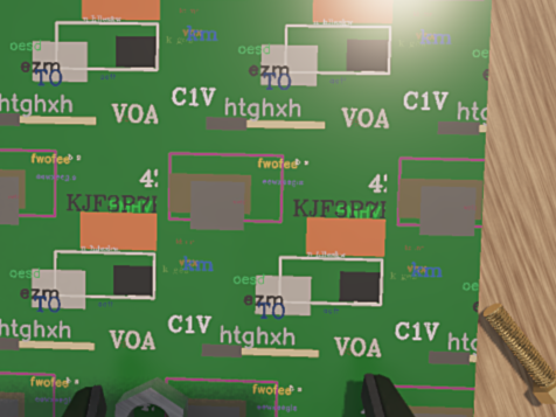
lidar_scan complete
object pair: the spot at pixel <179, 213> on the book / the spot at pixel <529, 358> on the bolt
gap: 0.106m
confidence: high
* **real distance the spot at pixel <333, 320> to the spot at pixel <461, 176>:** 0.047m
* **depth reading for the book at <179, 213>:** 0.144m
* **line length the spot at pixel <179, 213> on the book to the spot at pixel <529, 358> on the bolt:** 0.106m
